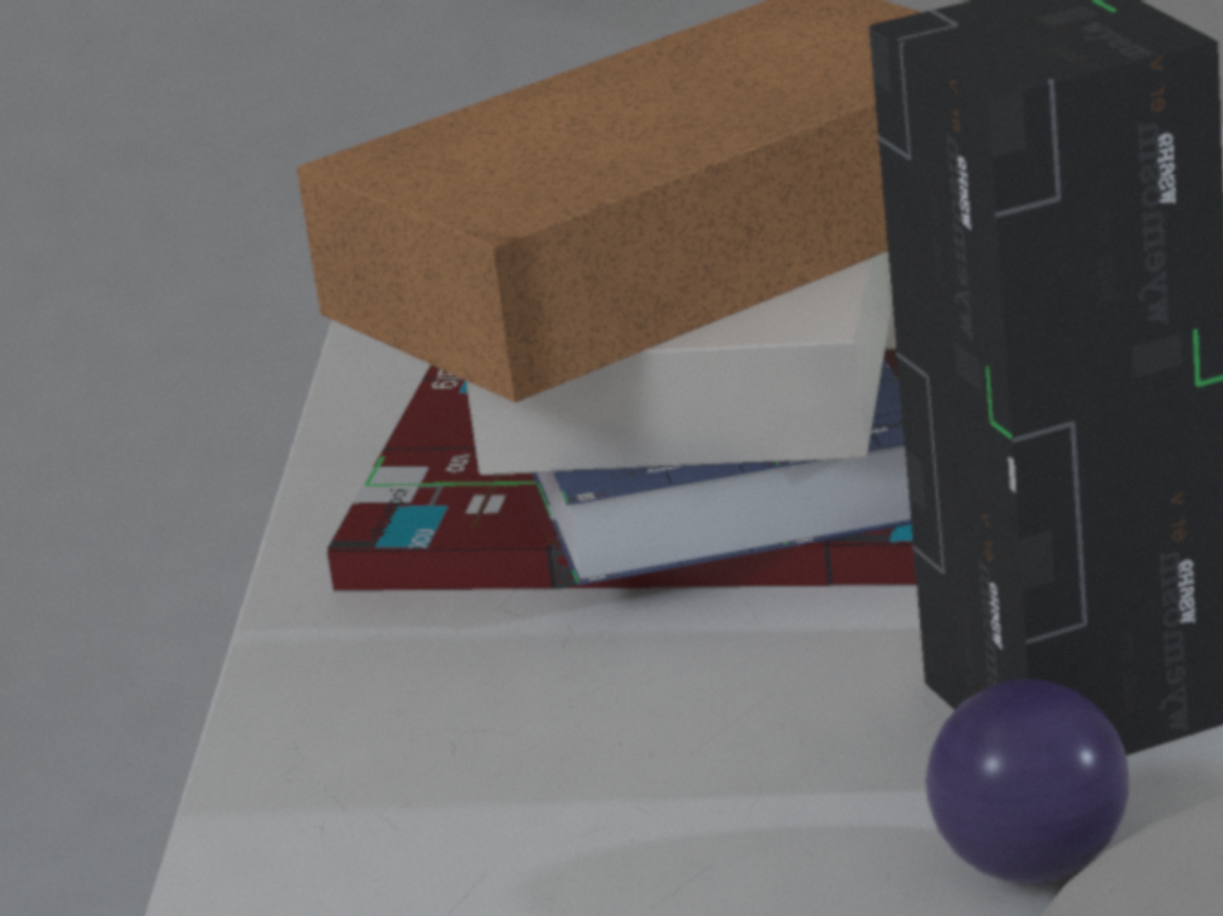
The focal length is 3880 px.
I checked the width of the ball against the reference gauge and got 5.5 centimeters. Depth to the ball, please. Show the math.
Actual span = 5.5 cm (as stated)
Endpoints: (956, 709), (1099, 853)
Apparent span = sqrt((1099 - 956)**2 + (853 - 709)**2) = 203 px
Distance = focal length * actual span / apparent span = 3880 * 5.5 / 203 = 105.1 cm
